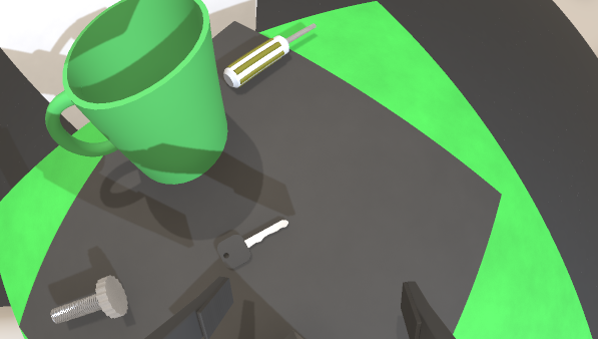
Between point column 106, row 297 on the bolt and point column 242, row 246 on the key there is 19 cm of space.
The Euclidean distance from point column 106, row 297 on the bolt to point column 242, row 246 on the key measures 19 cm.
